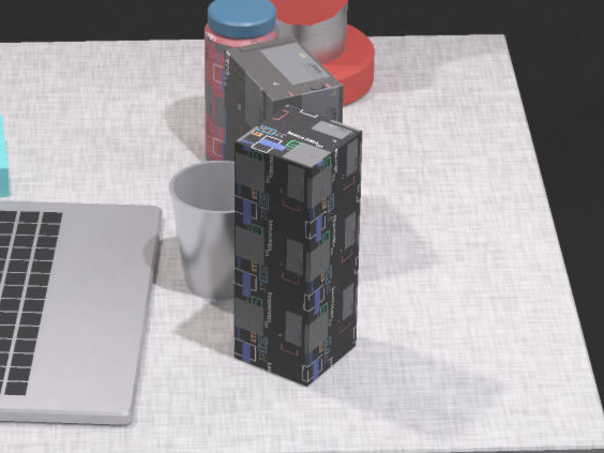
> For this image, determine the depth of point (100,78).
2.59 m
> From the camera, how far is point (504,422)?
2.14 m
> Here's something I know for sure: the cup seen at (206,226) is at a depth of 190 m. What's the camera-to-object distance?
190 m can't be right. It looks like about 2.23 m.
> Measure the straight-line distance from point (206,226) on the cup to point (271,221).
0.12 m
